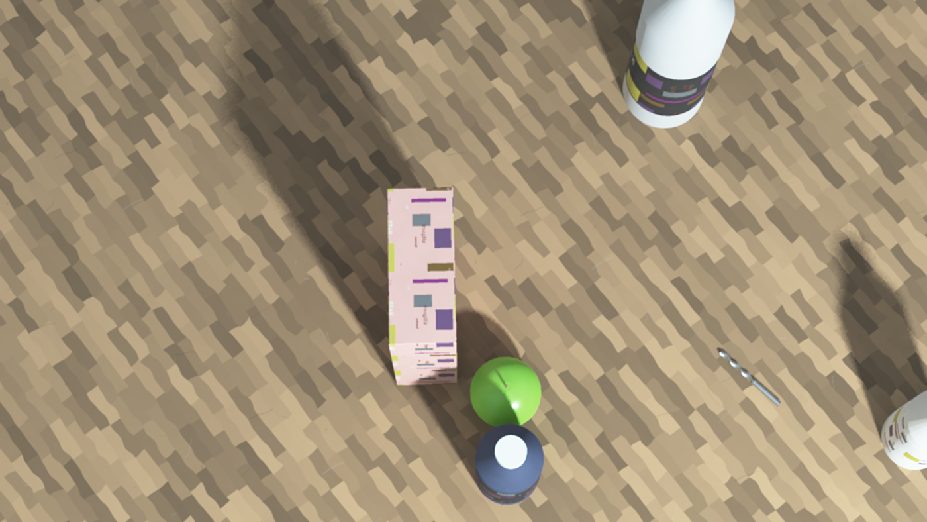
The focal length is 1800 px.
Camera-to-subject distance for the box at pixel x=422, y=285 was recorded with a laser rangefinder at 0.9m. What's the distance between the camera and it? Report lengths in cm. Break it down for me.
Distance ~ 90.0 cm (given)
There's nothing to calculate: the depth is 90.0 cm.
